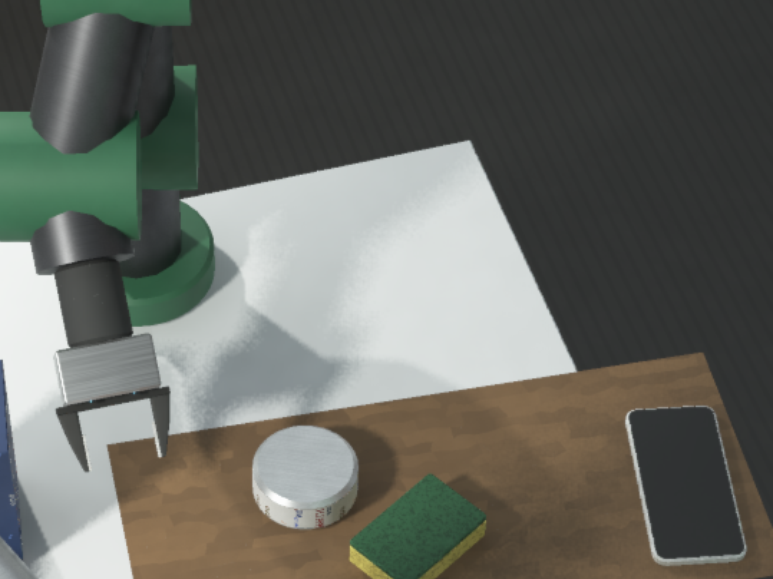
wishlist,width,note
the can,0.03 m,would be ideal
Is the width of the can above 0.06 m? yes
